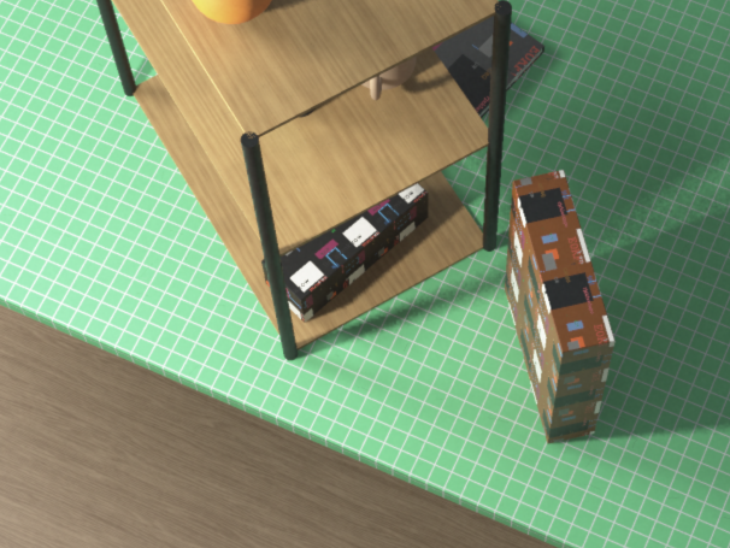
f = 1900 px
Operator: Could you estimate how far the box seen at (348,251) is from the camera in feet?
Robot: 7.3
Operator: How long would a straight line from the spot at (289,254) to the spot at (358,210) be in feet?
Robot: 0.7
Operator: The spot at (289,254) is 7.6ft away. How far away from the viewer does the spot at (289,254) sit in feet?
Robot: 7.6
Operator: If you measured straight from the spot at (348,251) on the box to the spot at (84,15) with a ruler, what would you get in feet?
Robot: 1.8
